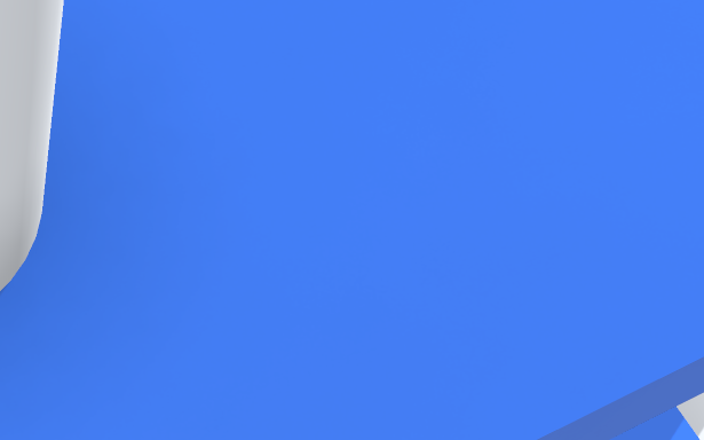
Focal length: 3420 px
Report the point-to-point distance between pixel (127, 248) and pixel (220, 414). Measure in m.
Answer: 0.04m.
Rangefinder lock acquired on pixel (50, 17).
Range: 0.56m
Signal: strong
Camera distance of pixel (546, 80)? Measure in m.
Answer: 0.65m.
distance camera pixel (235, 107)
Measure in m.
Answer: 0.64m.
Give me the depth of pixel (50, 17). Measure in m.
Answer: 0.56m.
